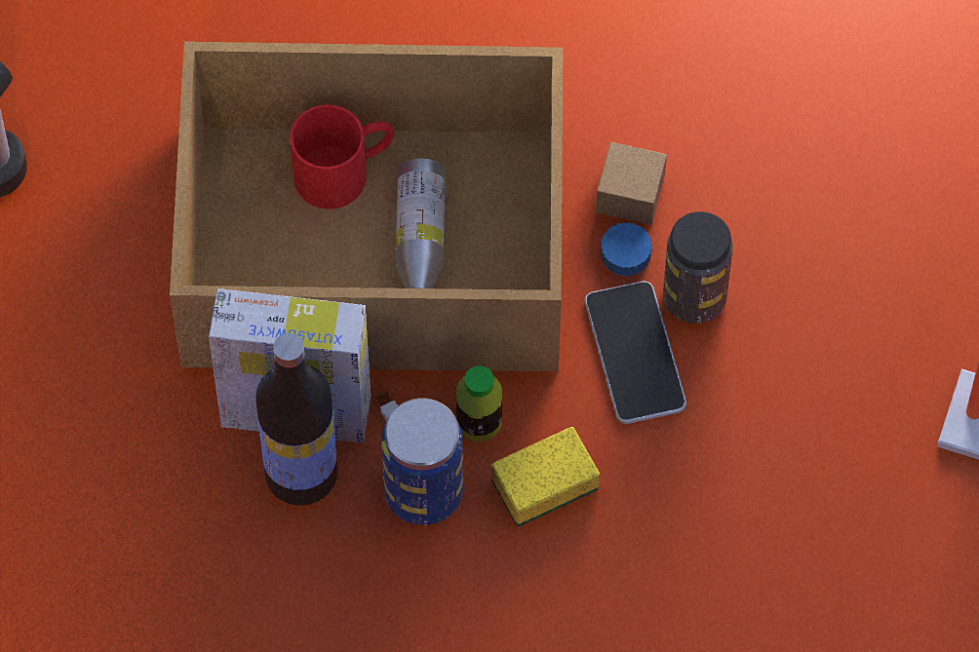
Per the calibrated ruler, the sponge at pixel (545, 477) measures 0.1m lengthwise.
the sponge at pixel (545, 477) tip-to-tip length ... 0.1m
